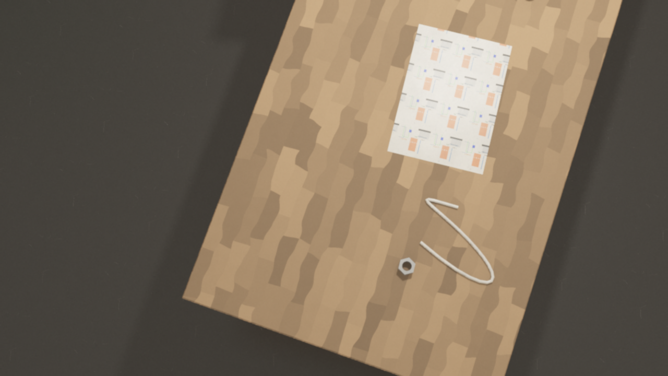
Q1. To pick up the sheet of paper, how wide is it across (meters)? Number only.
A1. 0.21

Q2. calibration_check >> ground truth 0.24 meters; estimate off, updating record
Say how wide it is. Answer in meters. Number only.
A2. 0.24

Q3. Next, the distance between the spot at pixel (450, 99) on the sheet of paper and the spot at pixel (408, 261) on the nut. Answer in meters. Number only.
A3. 0.43

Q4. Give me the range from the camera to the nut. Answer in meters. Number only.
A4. 2.45

